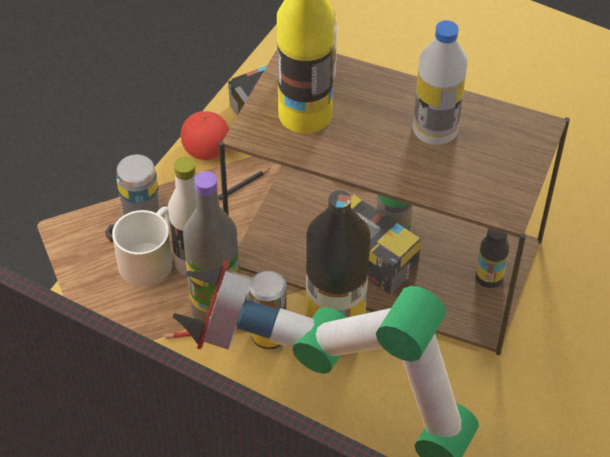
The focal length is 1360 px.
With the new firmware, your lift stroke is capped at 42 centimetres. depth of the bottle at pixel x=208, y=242 190 centimetres.
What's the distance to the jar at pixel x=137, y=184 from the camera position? 211 centimetres.
